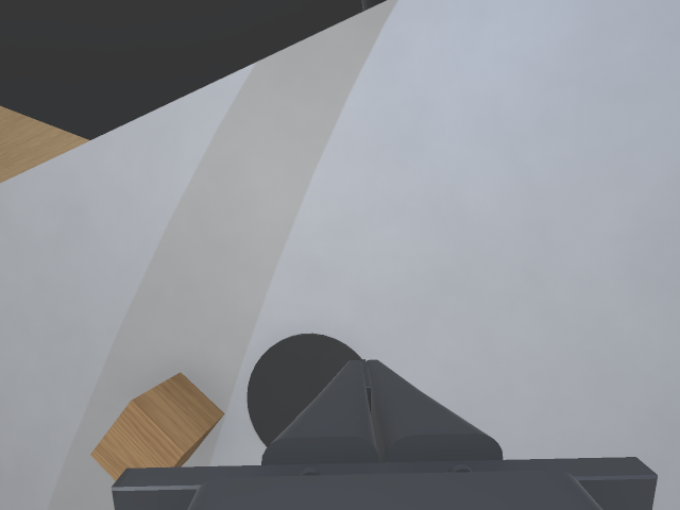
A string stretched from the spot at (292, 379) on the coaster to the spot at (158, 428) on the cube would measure 9 centimeters.
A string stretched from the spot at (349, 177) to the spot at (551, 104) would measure 14.7 centimeters.
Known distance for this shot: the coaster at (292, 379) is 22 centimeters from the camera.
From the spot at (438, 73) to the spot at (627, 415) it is 25.3 centimeters.
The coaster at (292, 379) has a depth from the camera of 22 centimeters.
